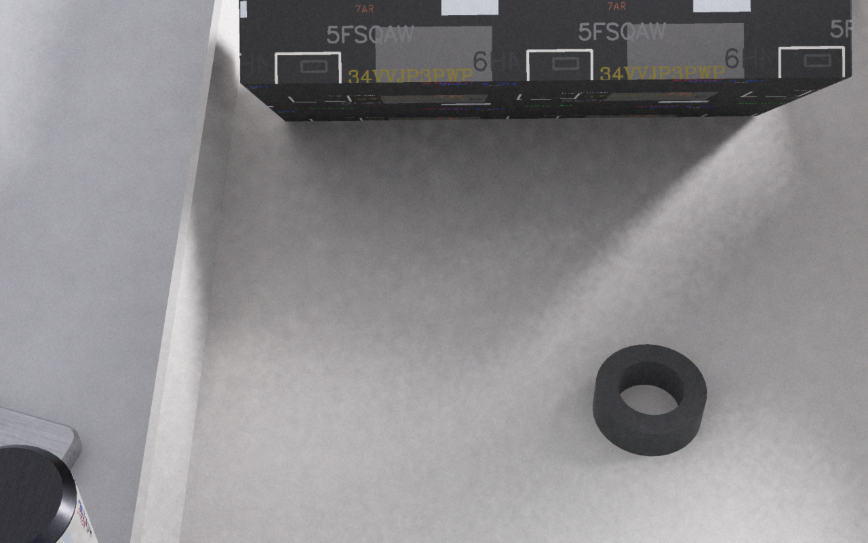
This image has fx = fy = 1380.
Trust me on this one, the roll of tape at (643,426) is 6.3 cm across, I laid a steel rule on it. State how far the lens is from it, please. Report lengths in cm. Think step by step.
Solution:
Physical size ≈ 6.3 cm (as stated)
Endpoints: (594, 387), (702, 413)
Size in the image = √((702 − 594)² + (413 − 387)²) = 111 px
Depth = focal length × physical size / size in the image = 1380 × 6.3 / 111 = 78.3 cm
